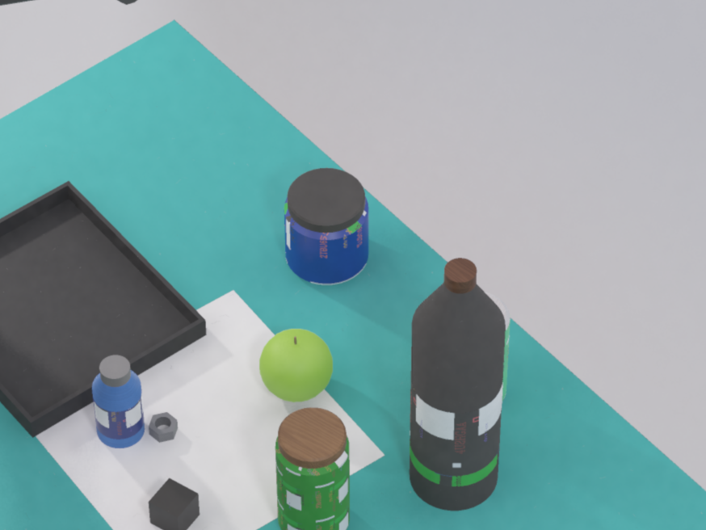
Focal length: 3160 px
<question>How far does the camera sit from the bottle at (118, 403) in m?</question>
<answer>3.1 meters.</answer>
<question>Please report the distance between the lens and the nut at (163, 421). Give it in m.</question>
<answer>3.17 meters.</answer>
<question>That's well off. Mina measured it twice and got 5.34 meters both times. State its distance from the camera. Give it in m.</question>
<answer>5.34 meters.</answer>
